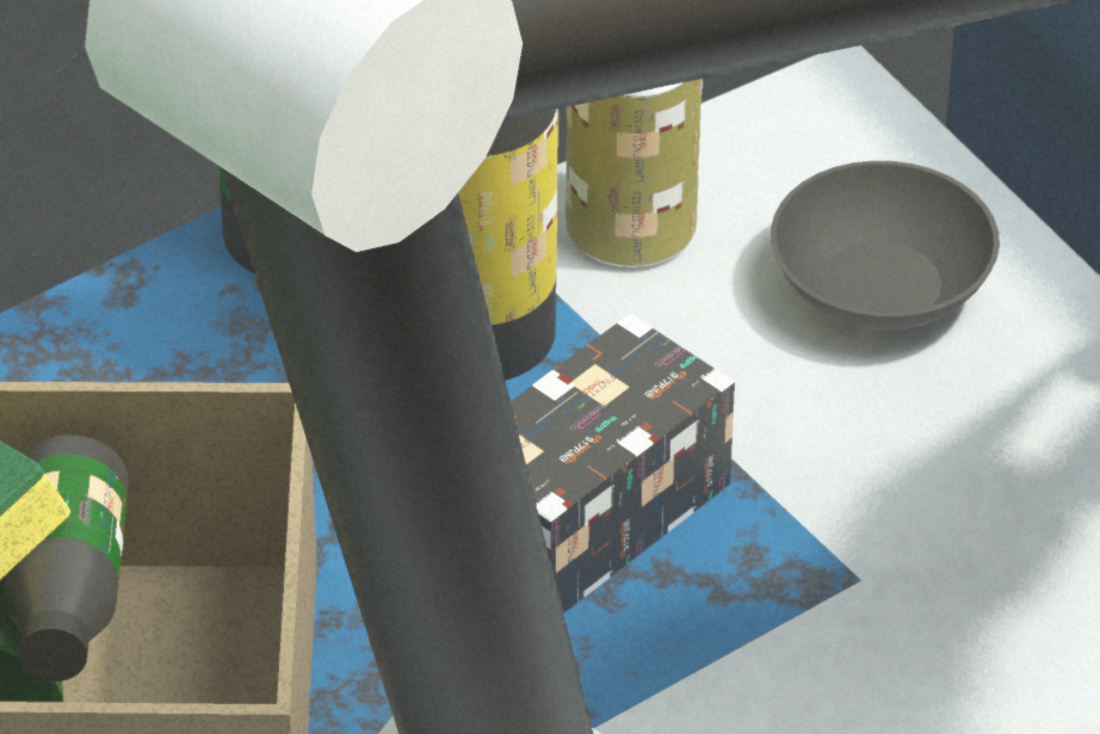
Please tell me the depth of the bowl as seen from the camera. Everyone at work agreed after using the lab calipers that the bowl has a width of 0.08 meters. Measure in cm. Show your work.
Physical span = 8.0 cm (from the question)
Opposite edges: (772, 245), (999, 245)
Span in the image = 999 - 772 = 227 px
Focal length ≈ 4740 px
Distance = focal length × physical span / span in the image = 4740 × 8.0 / 227 = 167.0 cm
